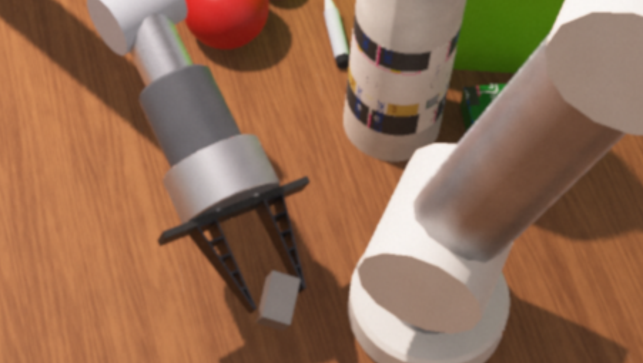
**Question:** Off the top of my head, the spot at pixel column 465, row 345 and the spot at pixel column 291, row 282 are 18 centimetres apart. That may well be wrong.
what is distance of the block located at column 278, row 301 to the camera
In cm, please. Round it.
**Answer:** 109 centimetres

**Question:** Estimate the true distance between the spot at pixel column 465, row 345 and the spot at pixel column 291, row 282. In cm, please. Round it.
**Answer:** 15 centimetres

